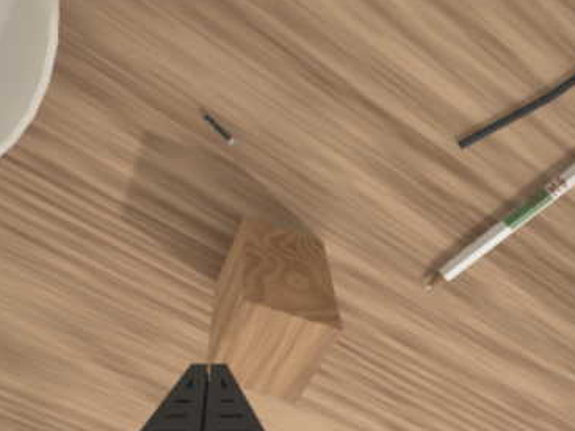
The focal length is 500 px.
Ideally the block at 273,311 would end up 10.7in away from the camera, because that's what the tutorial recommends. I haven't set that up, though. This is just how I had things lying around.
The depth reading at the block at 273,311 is 8.1in.
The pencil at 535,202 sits 10.2in from the camera.
